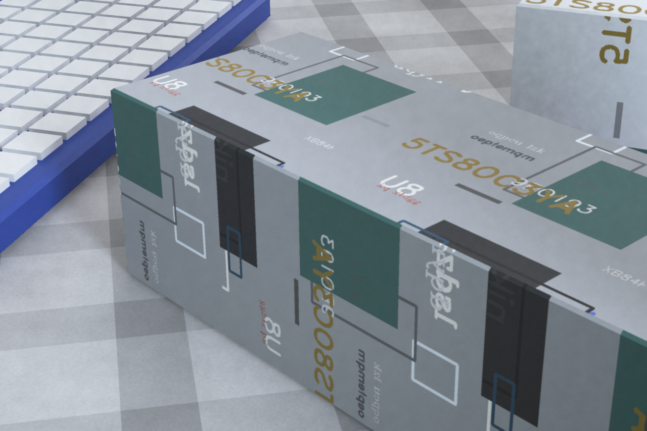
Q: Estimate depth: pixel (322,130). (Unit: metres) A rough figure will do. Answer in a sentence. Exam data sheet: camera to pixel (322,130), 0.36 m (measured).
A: The z-distance from the camera to pixel (322,130) is 0.36 m.
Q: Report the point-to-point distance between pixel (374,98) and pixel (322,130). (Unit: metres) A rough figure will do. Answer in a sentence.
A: Measured point to point, pixel (374,98) and pixel (322,130) are 0.03 m apart.
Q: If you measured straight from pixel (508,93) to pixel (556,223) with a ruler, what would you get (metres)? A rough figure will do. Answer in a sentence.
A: The distance from pixel (508,93) to pixel (556,223) is 0.27 m.
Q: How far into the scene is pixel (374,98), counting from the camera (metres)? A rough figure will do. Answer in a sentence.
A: Pixel (374,98) is at a depth of 0.38 m.
